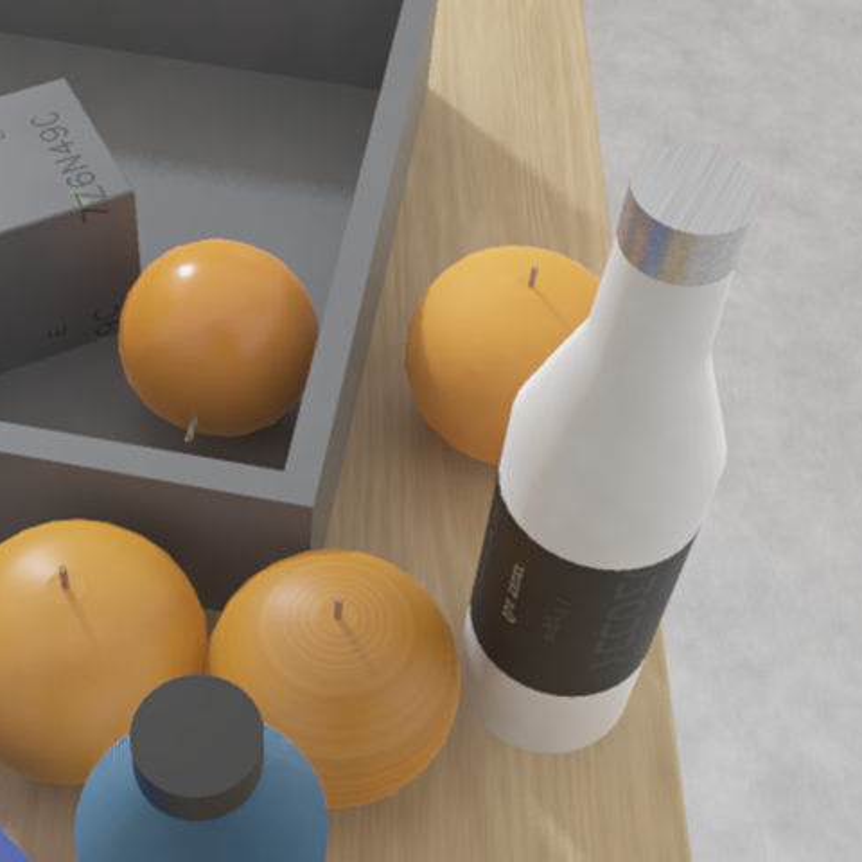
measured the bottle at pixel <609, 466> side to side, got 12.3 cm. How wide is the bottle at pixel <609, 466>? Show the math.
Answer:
True size ≈ 12.3 cm (from the question)
Answer: 12.3 cm
